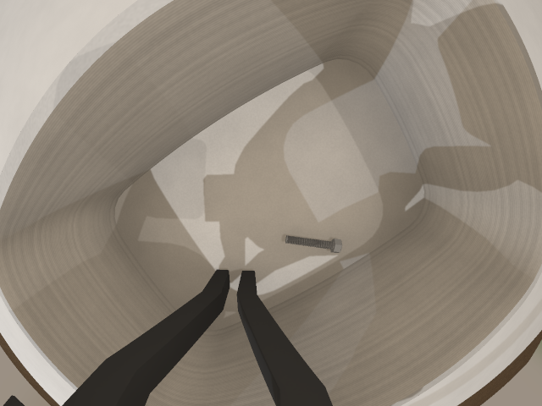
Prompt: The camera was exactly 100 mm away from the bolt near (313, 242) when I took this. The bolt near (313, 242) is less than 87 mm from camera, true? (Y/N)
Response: N

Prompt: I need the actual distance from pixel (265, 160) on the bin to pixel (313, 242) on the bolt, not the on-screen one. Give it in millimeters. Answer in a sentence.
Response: I get 42 mm.

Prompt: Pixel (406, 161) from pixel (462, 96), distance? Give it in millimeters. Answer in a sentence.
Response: It comes to 52 mm.

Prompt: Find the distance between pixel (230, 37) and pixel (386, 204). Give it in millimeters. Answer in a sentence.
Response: It comes to 98 mm.

